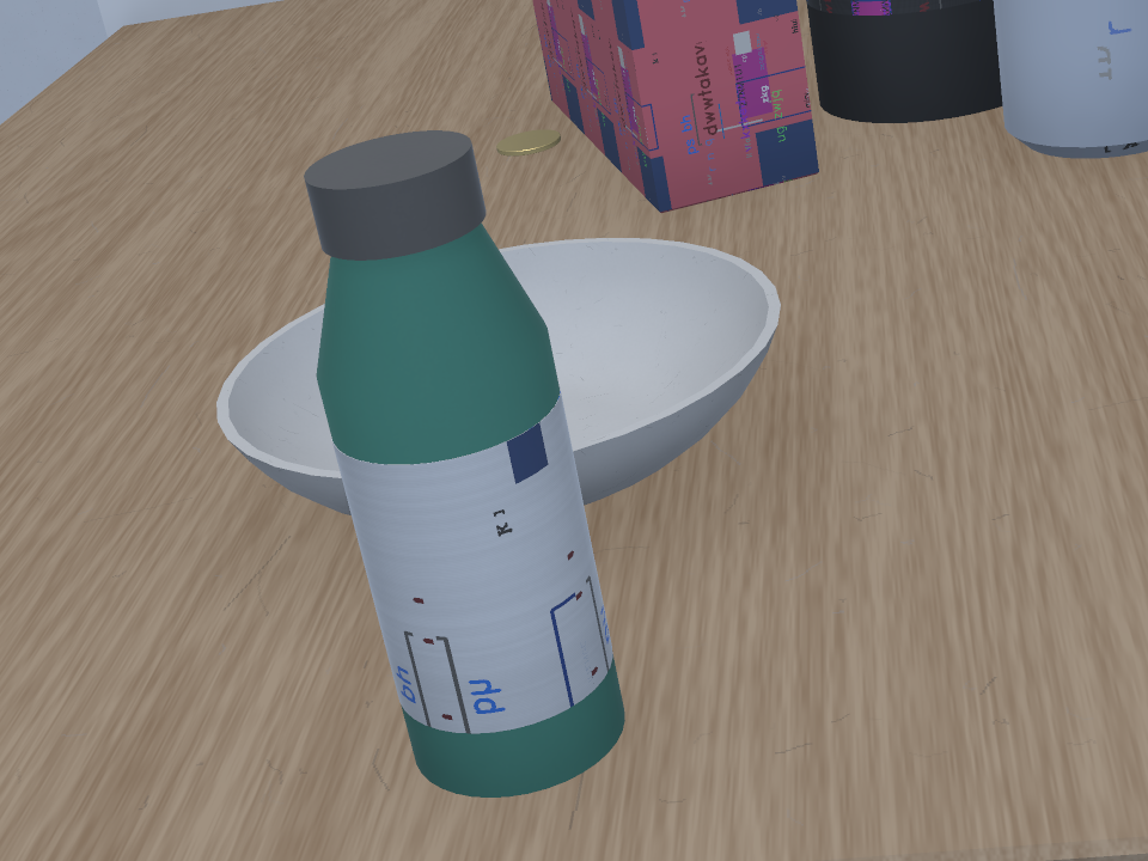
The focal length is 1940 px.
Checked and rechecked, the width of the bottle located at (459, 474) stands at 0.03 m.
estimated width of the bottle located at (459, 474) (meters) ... 0.03
